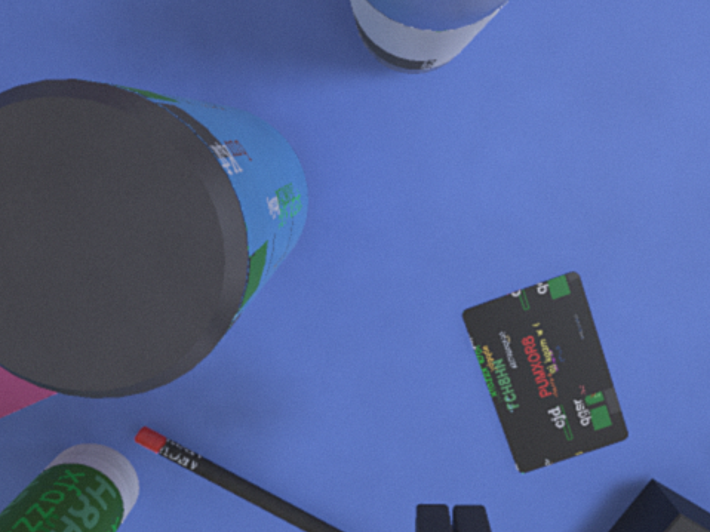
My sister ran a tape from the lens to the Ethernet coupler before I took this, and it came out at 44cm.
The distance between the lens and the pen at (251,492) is 25cm.
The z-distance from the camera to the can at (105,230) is 12cm.
